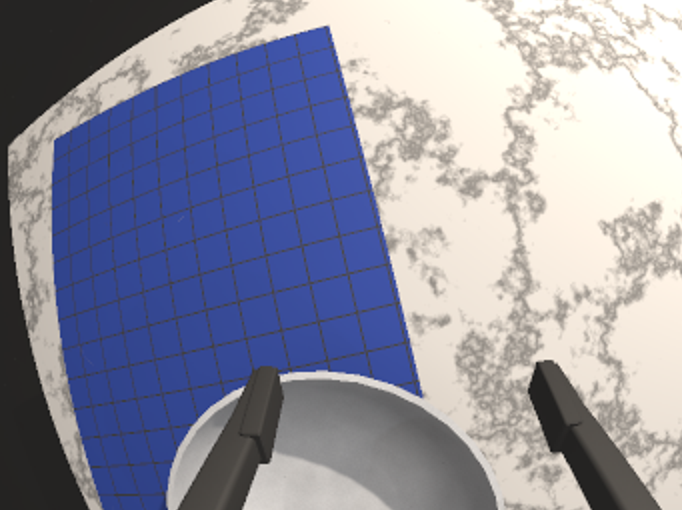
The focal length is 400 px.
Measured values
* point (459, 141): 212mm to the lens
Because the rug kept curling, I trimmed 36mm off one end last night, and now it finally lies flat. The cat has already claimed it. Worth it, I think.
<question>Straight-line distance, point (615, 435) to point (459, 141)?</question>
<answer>187mm</answer>
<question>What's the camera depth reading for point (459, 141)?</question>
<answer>212mm</answer>
